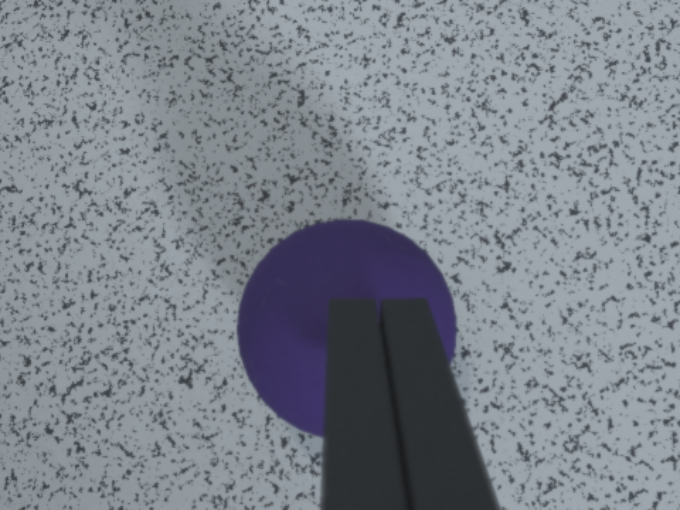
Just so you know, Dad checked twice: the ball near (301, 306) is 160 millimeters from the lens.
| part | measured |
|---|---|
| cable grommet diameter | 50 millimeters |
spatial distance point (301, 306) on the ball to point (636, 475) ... 104 millimeters
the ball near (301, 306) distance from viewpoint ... 160 millimeters
